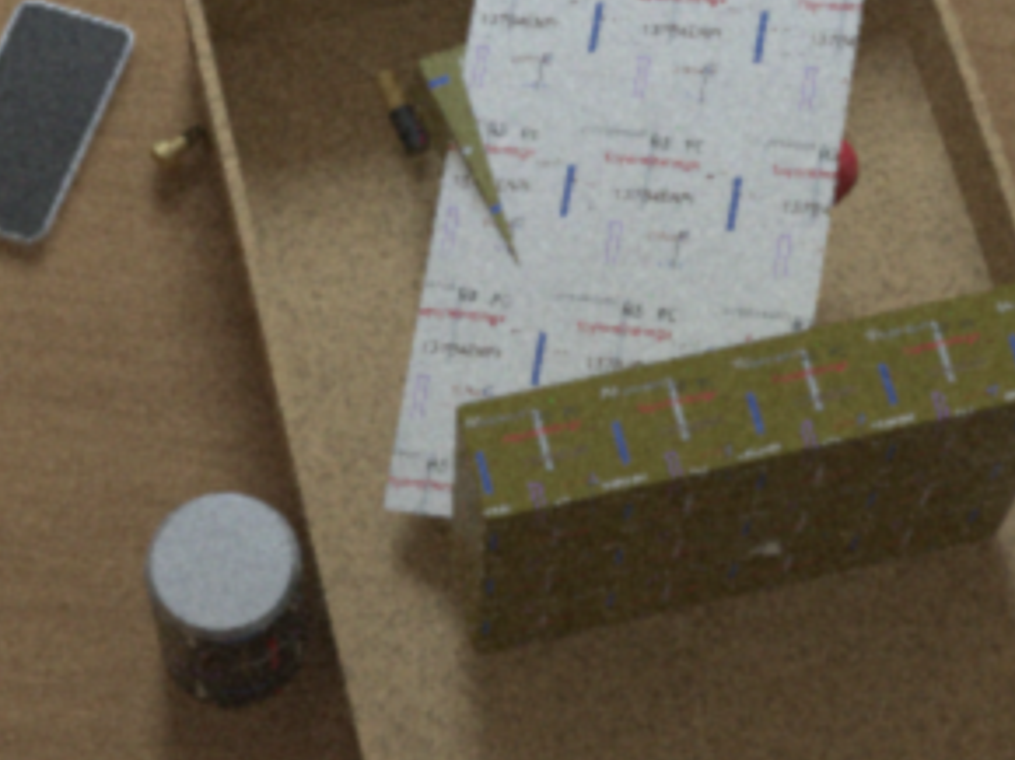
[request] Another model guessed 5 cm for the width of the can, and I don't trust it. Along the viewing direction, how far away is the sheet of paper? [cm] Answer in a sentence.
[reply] I'd estimate 157 cm.
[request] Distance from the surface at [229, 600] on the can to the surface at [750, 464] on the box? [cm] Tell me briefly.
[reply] approx 26 cm
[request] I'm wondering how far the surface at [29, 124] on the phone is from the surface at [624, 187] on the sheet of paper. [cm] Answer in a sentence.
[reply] My estimate is 34 cm.
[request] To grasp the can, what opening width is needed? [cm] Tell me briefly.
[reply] About 7 cm.
